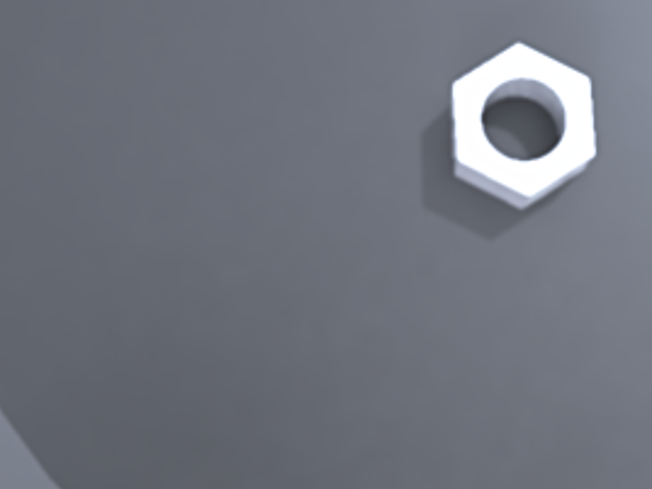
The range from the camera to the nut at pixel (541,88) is 8in.
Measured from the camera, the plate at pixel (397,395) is 8in away.
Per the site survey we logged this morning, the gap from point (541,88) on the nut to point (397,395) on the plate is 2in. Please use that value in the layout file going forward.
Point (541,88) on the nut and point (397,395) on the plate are 2in apart.
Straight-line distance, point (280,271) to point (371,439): 1in.
